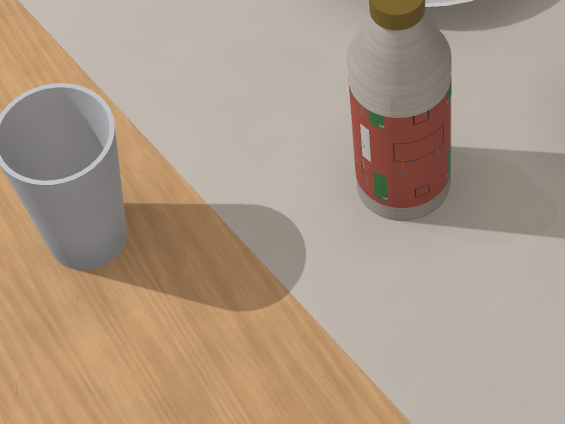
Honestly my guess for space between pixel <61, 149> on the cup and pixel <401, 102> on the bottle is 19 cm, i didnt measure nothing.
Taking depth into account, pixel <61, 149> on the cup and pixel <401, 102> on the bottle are 22 cm apart.
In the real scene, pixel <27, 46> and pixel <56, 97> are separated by 17 cm, point to point.
